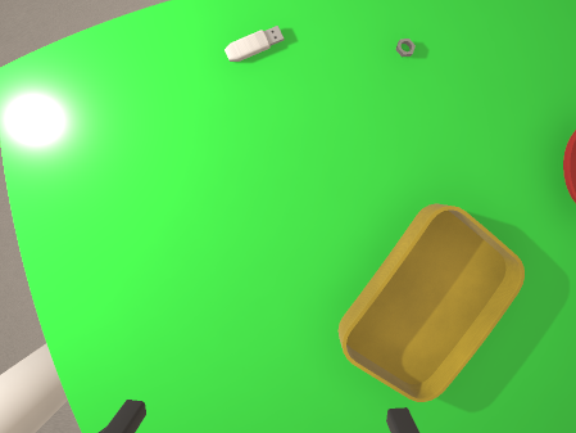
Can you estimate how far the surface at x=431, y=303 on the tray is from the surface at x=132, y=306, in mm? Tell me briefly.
Close to 242 mm.
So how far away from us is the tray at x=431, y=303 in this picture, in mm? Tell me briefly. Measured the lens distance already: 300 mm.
Based on your figure, 300 mm.
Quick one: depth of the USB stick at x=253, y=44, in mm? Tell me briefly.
280 mm.
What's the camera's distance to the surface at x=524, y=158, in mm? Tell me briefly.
292 mm from the camera.
